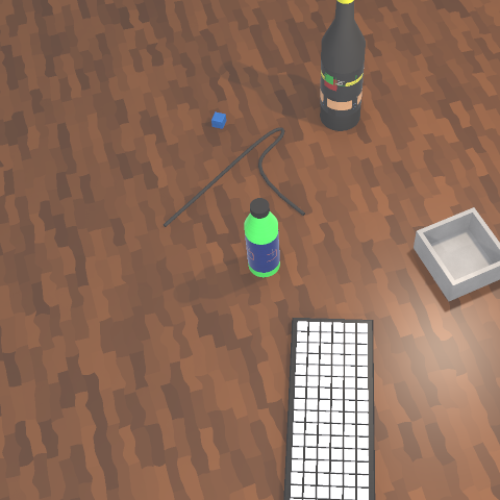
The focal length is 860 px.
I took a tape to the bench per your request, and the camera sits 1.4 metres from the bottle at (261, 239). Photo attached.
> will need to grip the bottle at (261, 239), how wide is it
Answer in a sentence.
The physical width of the bottle at (261, 239) comes out to 0.05 metres.
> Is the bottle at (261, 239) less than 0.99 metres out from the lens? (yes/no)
no
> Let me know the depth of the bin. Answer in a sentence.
The distance between the lens and the bin is 1.51 metres.
